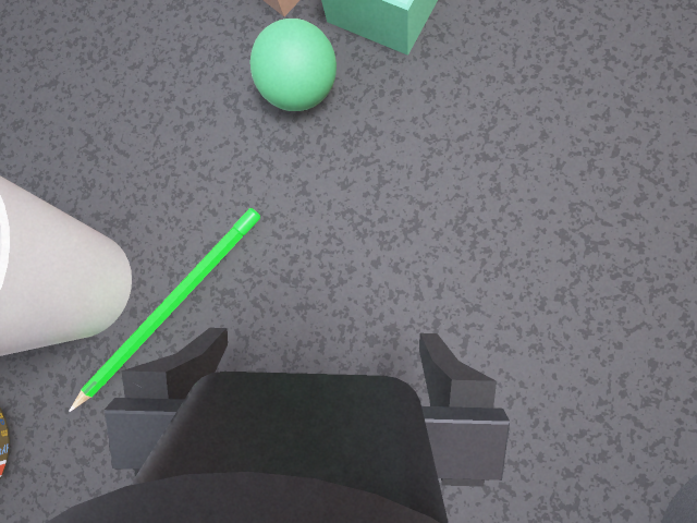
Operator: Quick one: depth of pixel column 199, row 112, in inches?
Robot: Roughly 10.2 inches.
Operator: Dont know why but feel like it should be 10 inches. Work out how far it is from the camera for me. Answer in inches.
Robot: Roughly 10.2 inches.
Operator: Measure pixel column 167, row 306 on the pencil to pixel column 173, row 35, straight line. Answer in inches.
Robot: Roughly 6.2 inches.
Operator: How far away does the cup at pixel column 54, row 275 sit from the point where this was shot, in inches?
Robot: Roughly 7.2 inches.
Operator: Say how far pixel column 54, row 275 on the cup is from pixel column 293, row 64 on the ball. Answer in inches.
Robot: Roughly 5.3 inches.
